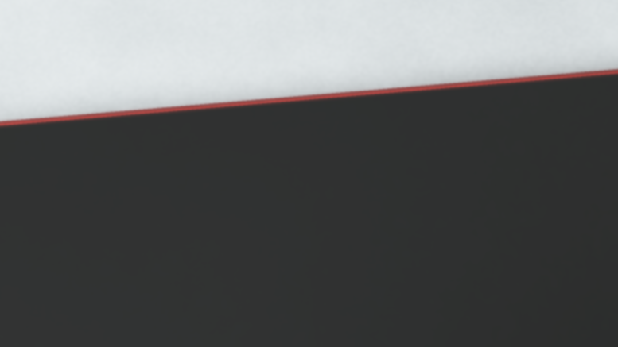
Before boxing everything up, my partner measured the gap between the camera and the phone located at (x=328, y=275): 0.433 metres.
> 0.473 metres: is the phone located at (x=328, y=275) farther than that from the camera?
No.
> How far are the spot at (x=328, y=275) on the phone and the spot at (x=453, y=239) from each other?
0.021 metres.
